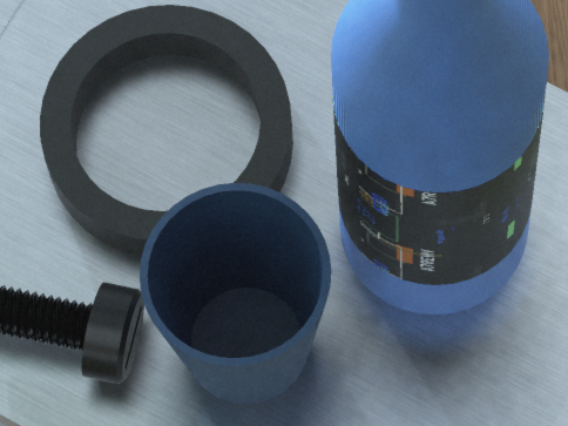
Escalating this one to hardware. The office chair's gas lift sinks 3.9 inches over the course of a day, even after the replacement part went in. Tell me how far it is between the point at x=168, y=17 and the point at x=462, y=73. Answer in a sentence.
Taking depth into account, the point at x=168, y=17 and the point at x=462, y=73 are 9.9 inches apart.
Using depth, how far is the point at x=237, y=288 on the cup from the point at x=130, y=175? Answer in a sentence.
The distance from the point at x=237, y=288 on the cup to the point at x=130, y=175 is 2.6 inches.
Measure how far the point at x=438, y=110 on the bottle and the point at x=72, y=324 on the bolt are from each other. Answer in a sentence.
Between the point at x=438, y=110 on the bottle and the point at x=72, y=324 on the bolt, the distance is 9.1 inches.
